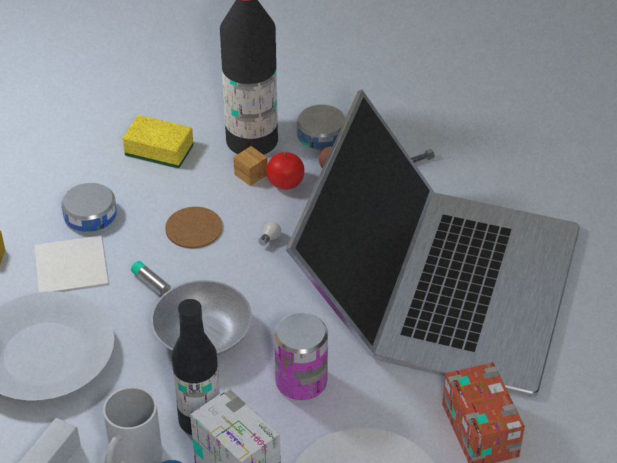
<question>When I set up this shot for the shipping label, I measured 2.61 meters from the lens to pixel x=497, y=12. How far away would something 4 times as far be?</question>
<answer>10.44 meters</answer>
